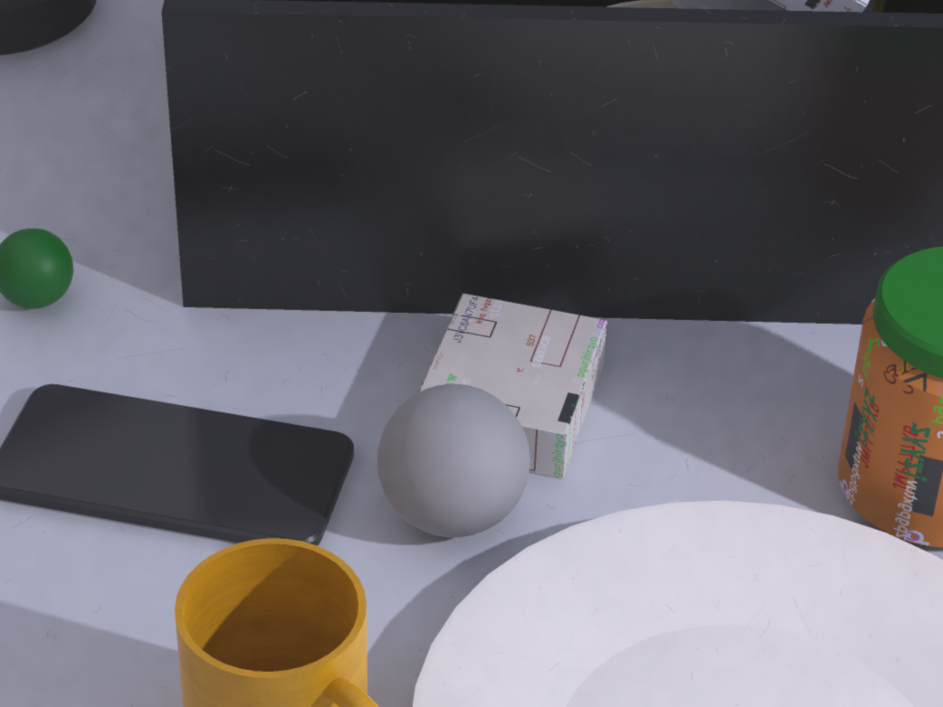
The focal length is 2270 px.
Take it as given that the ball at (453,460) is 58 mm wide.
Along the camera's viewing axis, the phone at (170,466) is 913 mm out.
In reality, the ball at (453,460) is 58 mm wide.
